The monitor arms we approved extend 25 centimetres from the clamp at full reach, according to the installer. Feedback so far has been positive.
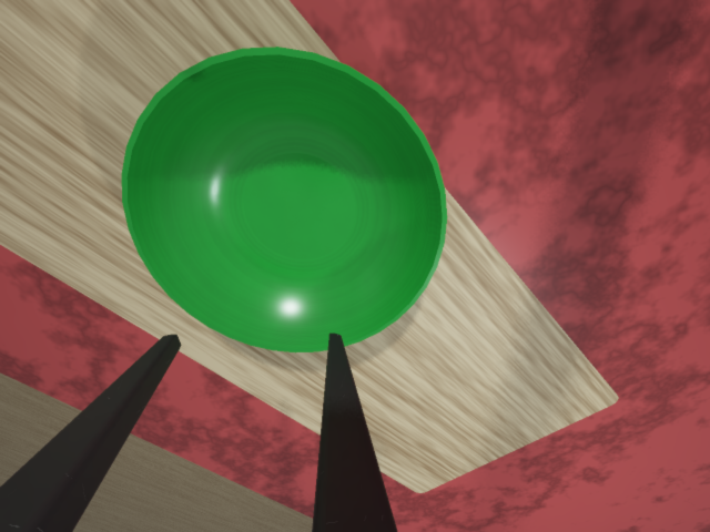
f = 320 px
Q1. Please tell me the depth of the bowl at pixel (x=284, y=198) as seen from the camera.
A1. 23 centimetres

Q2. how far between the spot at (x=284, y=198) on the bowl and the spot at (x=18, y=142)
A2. 18 centimetres

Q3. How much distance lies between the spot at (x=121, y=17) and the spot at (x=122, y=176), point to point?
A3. 9 centimetres

